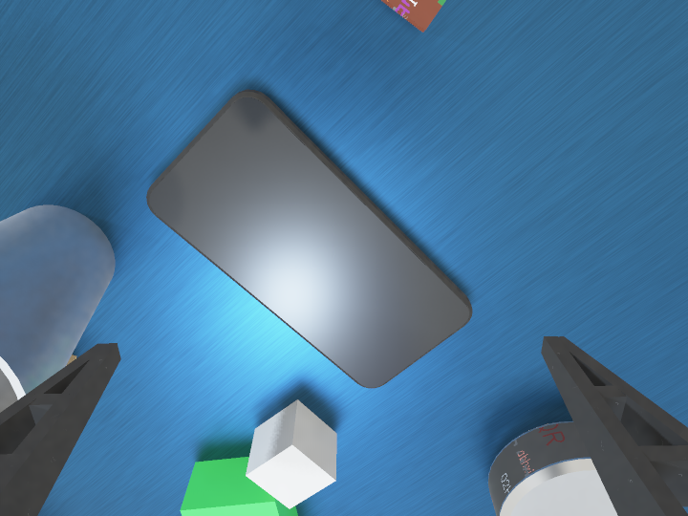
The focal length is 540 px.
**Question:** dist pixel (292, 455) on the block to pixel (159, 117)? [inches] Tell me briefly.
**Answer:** approx 6.9 inches

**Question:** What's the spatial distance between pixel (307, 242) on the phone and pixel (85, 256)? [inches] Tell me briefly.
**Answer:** Roughly 3.8 inches.

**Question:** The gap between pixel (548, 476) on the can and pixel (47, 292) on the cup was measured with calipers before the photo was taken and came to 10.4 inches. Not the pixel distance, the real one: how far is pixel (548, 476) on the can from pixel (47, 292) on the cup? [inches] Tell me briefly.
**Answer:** It's 10.4 inches.

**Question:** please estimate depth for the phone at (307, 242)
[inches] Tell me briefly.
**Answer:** The camera is 10.3 inches from the phone at (307, 242).

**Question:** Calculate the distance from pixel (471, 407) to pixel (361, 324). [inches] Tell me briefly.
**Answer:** It comes to 3.6 inches.

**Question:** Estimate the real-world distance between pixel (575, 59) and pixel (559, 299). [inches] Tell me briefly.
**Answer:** Straight line: 4.8 inches.

